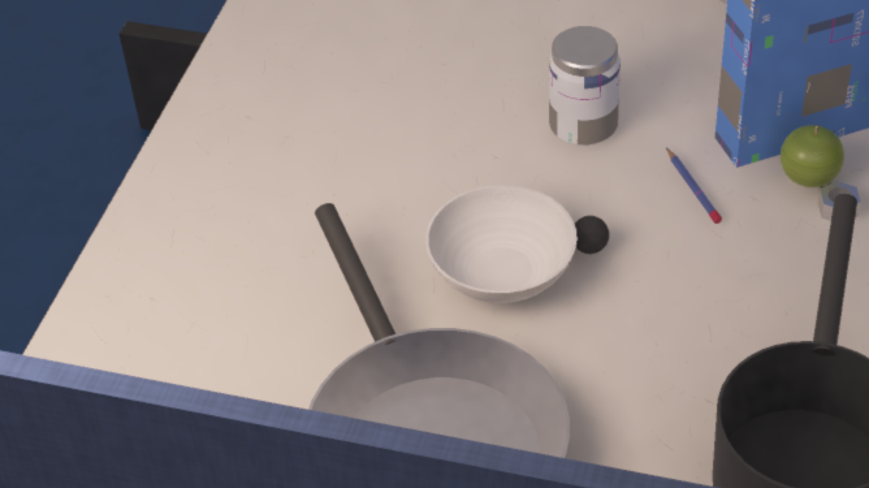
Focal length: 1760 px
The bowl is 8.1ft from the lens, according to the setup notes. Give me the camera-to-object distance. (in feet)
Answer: 8.1ft
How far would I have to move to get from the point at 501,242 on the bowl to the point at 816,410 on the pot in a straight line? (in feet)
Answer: 1.7ft
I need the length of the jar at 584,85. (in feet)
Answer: 0.6ft
